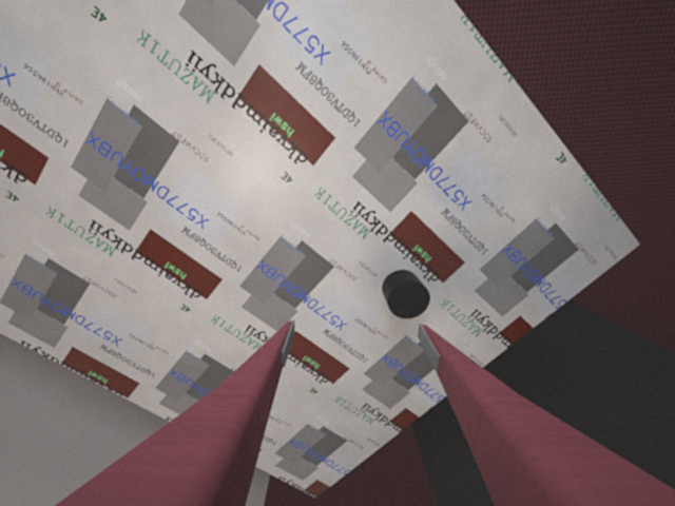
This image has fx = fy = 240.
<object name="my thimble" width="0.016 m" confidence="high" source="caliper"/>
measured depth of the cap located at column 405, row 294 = 0.231 m
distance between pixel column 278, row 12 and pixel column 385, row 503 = 2.112 m
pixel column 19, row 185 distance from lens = 0.222 m
